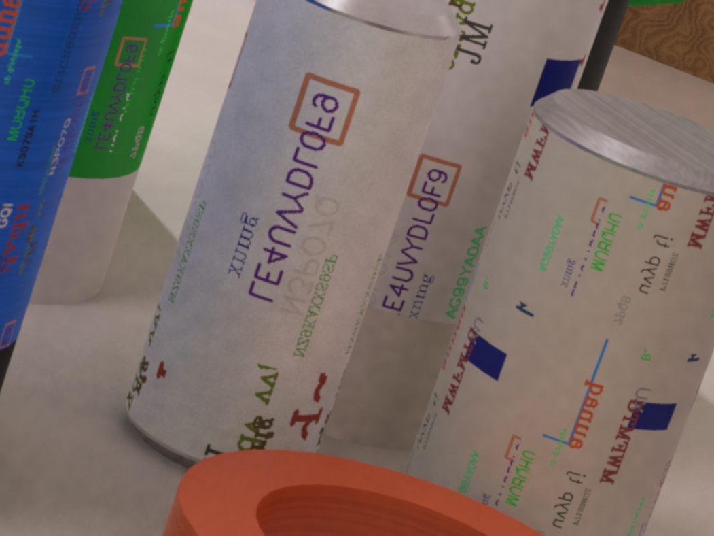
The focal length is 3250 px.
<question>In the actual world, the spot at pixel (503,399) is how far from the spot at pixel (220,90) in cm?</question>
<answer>Approximately 43.1 centimeters.</answer>
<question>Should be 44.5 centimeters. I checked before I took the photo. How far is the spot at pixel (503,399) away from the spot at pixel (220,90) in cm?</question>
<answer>You said it's 44.5 centimeters.</answer>
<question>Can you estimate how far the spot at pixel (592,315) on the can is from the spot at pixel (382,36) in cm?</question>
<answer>It comes to 9.1 centimeters.</answer>
